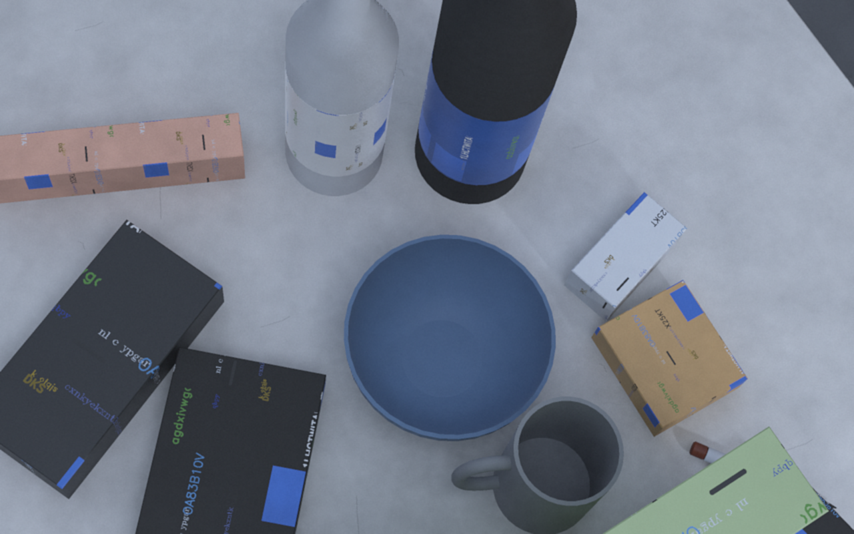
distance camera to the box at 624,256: 1199 mm
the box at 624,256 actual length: 93 mm
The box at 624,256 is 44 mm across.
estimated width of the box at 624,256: 44 mm
